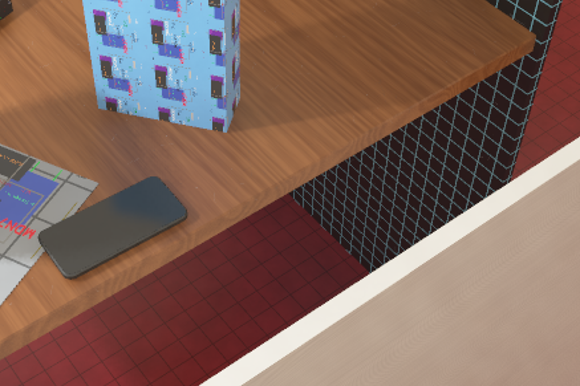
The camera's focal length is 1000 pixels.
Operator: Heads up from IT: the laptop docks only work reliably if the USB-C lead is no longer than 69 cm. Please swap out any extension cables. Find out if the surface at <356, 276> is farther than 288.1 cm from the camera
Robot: no
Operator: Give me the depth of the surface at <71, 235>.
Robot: 104.6 cm
